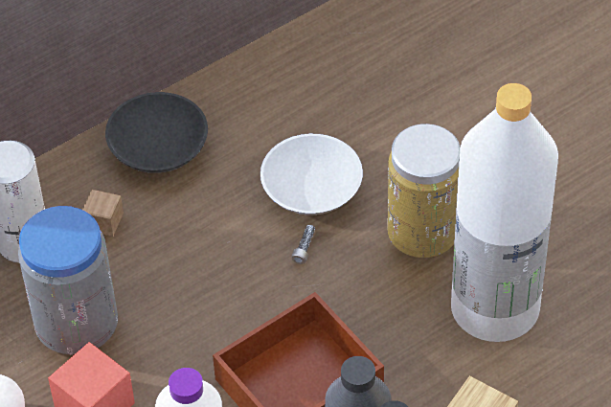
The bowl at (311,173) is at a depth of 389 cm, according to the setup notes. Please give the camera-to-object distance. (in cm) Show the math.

Depth ≈ 389.0 cm (from the question)
Answer: 389.0 cm
